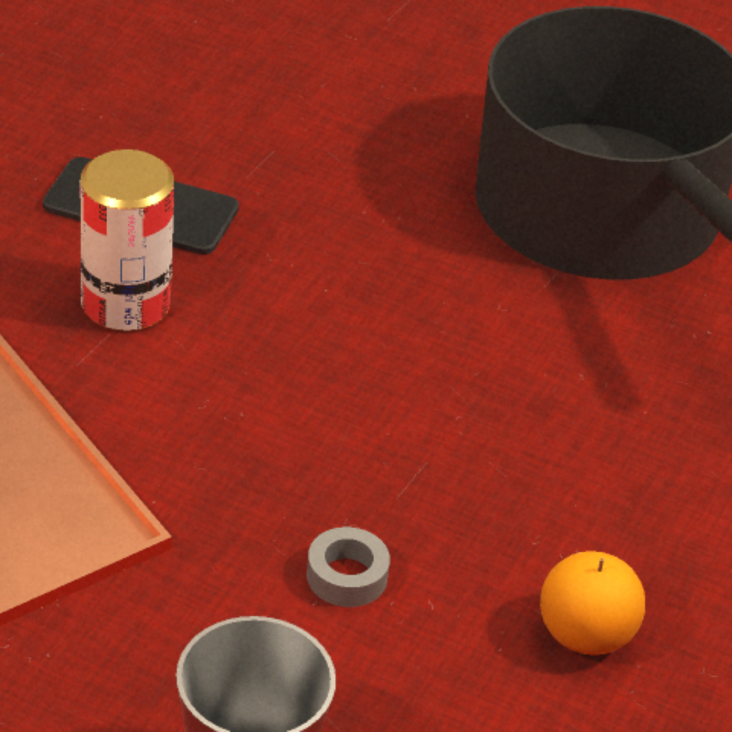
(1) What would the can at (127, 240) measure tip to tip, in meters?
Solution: 0.13
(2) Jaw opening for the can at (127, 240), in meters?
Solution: 0.06
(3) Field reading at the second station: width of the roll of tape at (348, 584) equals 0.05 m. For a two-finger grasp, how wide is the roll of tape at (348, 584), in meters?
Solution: 0.05
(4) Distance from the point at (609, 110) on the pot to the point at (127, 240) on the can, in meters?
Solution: 0.45
